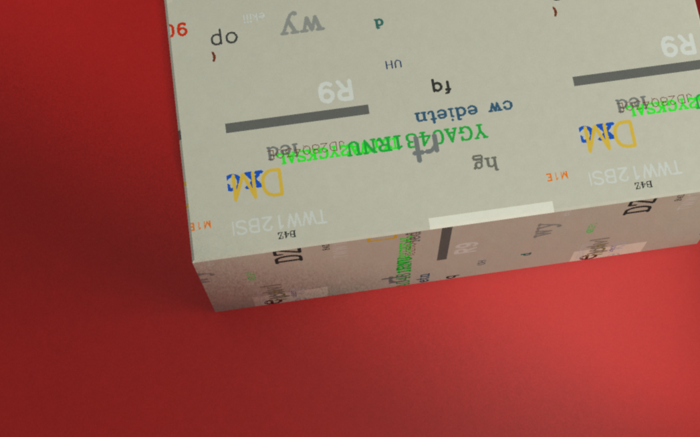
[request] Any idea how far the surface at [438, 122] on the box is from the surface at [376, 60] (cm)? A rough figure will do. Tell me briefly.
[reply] Straight line: 3 cm.
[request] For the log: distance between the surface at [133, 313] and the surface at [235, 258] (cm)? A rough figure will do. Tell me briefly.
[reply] Around 7 cm, point to point.
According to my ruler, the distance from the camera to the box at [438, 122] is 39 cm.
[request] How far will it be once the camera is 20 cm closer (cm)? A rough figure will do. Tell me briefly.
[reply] That would be 19 cm.
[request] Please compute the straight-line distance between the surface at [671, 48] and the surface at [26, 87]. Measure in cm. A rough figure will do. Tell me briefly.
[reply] 23 cm
